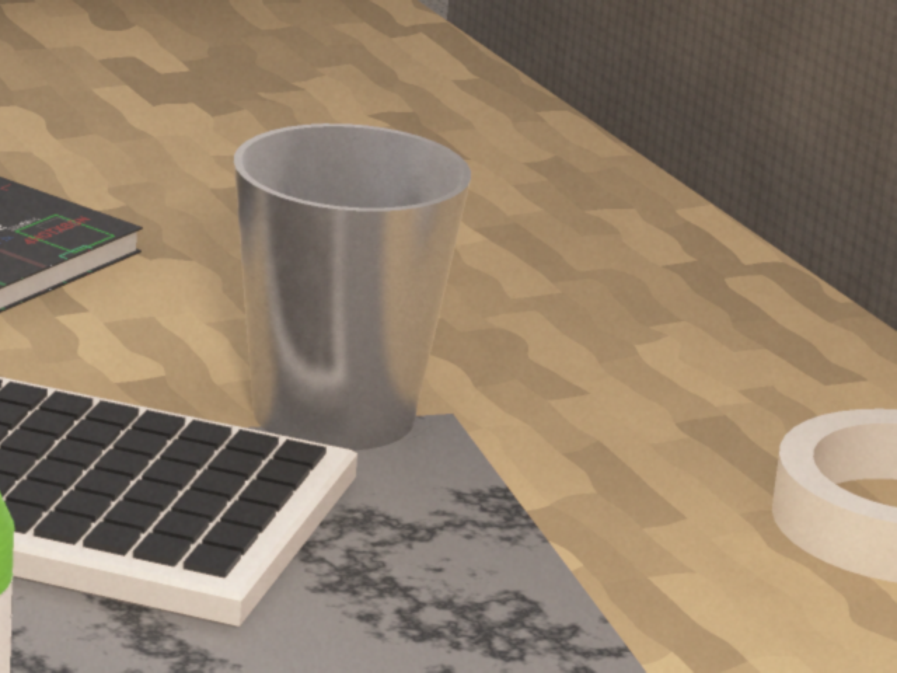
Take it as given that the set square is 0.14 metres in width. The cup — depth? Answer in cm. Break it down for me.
Physical size ≈ 7.8 cm
Edge pixels: (242, 262), (441, 304)
Apparent size = √((441 − 242)² + (304 − 262)²) = 203 px
Focal length ≈ 3550 px
Depth = focal length × physical size ÷ apparent size = 3550 × 7.8 ÷ 203 = 136.4 cm
